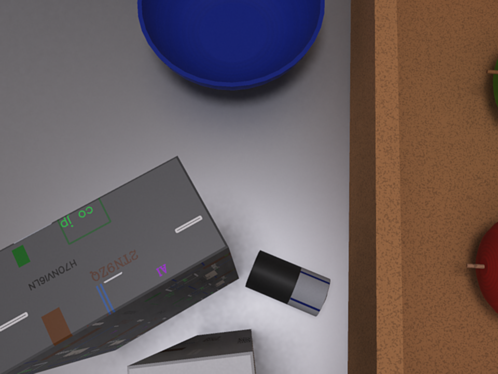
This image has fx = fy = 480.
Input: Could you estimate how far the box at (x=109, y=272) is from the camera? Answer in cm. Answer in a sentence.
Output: The depth is 16.5 cm.
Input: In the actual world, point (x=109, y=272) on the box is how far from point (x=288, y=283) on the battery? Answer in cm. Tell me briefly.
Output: Somewhere around 15.9 cm.
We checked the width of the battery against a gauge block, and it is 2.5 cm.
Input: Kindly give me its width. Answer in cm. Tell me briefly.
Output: 2.5 cm
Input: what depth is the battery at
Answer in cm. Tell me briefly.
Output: Depth: 30.3 cm.
